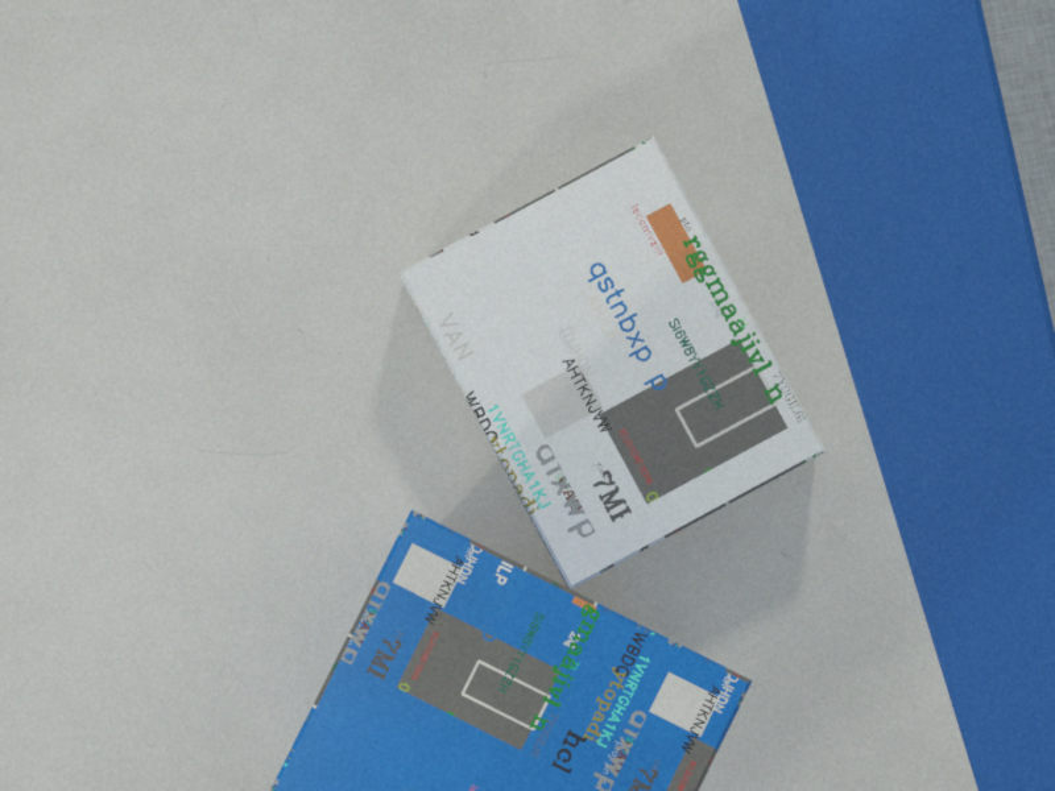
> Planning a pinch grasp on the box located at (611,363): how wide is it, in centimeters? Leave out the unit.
7
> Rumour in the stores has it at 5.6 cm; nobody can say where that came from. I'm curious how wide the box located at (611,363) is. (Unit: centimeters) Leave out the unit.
7
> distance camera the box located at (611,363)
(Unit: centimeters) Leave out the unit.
72.5
